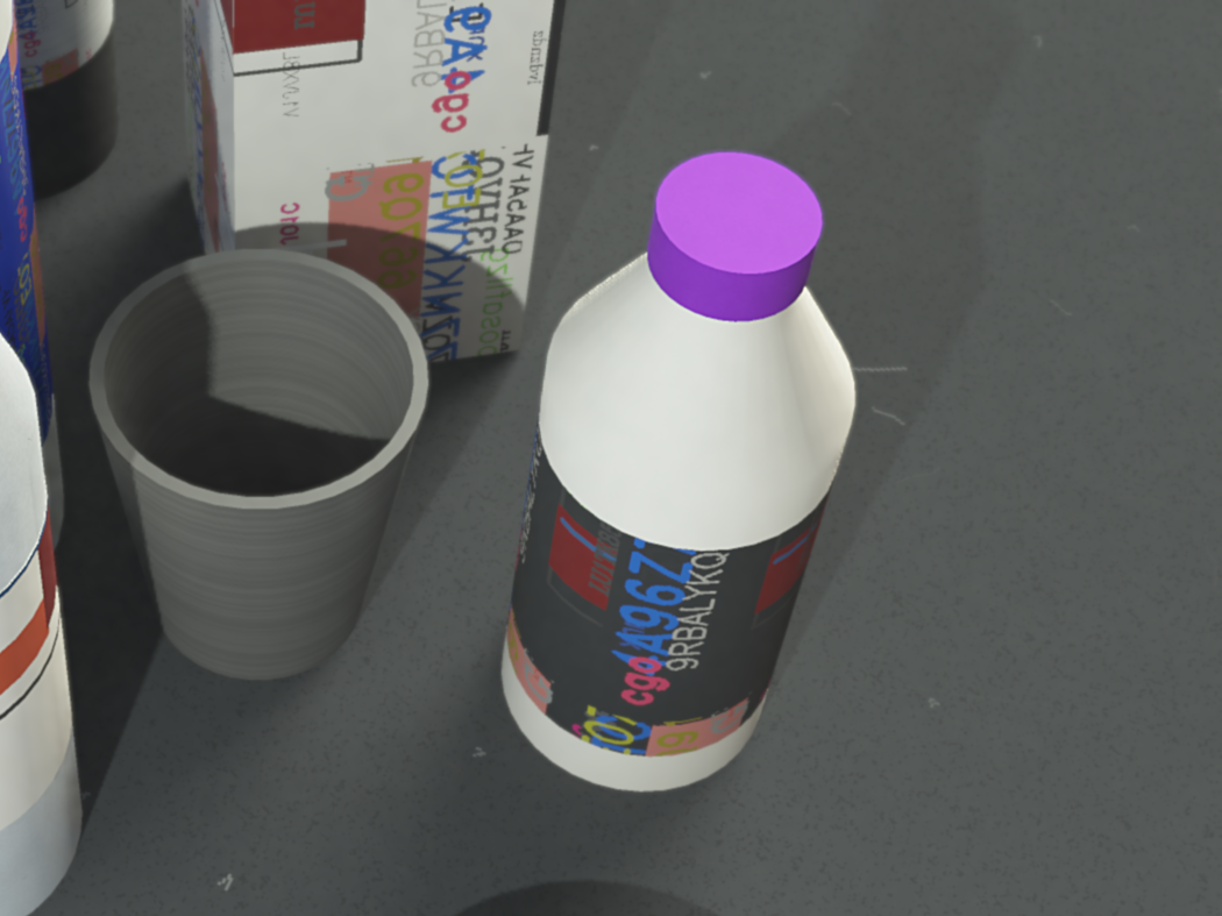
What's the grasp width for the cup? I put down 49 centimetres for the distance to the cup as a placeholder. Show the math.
Depth ≈ 50.0 cm
Endpoints: (122, 503), (421, 412)
Apparent size = √((421 - 122)² + (503 - 412)²) = 313 px
Focal length ≈ 2410 px
Physical size = depth × apparent size / focal length = 50.0 × 313 / 2410 = 6.5 cm
